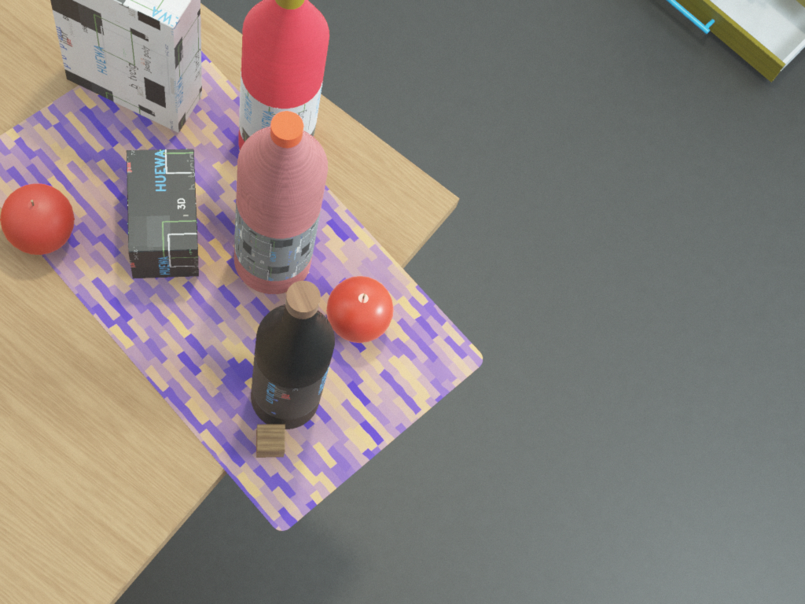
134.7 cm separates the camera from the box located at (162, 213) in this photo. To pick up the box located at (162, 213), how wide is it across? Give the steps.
Distance from the camera = 134.7 cm (given)
Edge pixels: (127, 214), (196, 212)
Size in the image = √((196 - 127)² + (214 - 212)²) = 69 px
Focal length ≈ 1250 px
True size = distance from the camera · size in the image / focal length = 134.7 · 69 / 1250 = 7.4 cm
